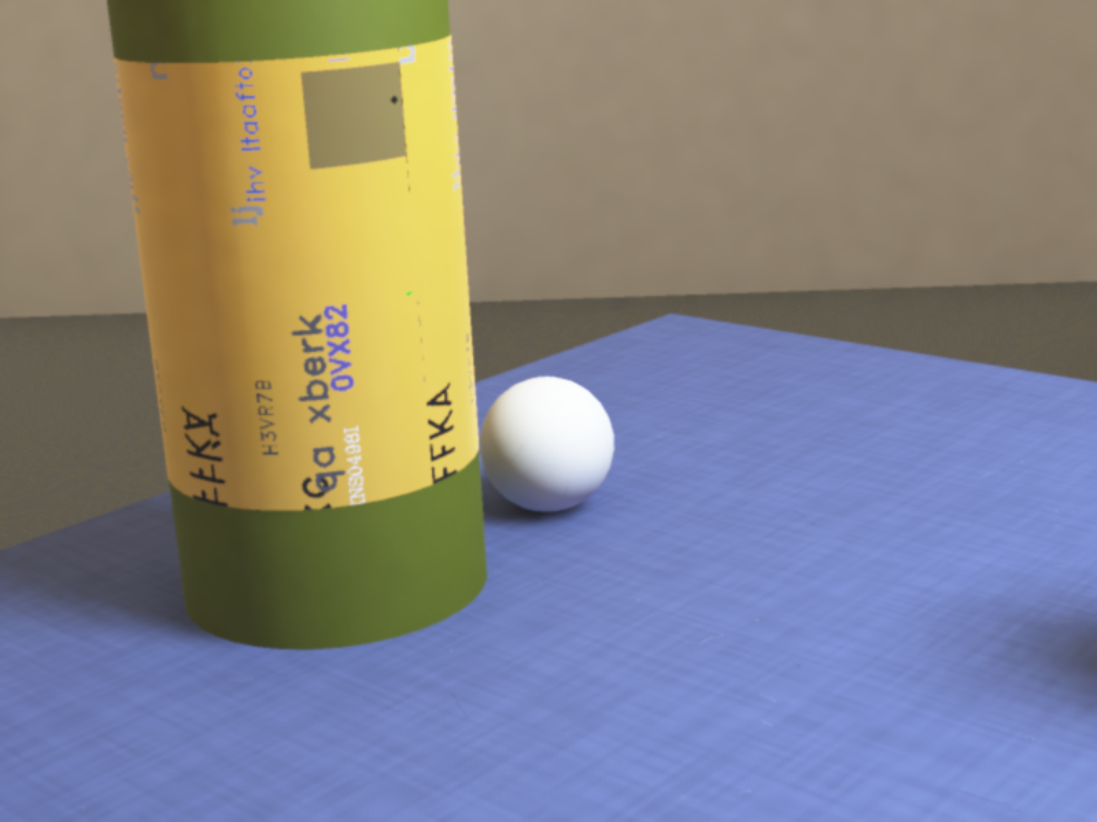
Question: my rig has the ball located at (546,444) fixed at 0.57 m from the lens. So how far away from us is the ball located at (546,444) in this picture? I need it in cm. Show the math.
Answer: Distance from the camera = 57.0 cm (from the question)
So the depth is 57.0 cm.
